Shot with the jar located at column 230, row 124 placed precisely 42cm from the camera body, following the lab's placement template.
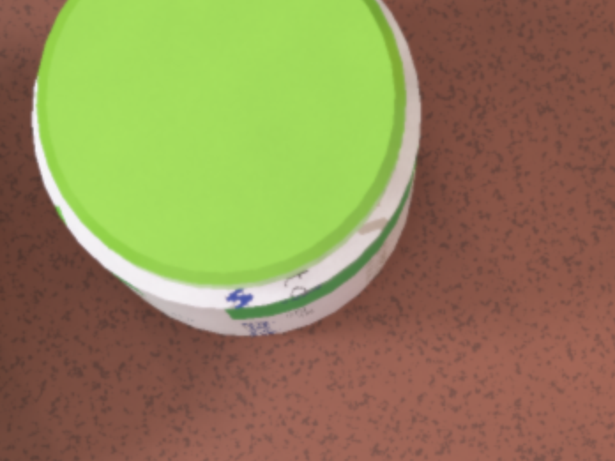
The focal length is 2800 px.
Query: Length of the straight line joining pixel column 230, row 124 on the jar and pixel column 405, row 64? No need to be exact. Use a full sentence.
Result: Going straight from pixel column 230, row 124 on the jar to pixel column 405, row 64 covers 3cm.
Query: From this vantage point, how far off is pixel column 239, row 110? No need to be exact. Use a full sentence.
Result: The camera is separated from pixel column 239, row 110 by 42cm.
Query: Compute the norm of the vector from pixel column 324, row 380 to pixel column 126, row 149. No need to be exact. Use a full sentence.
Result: From pixel column 324, row 380 to pixel column 126, row 149 it is 11cm.
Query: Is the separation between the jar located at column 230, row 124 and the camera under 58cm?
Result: yes
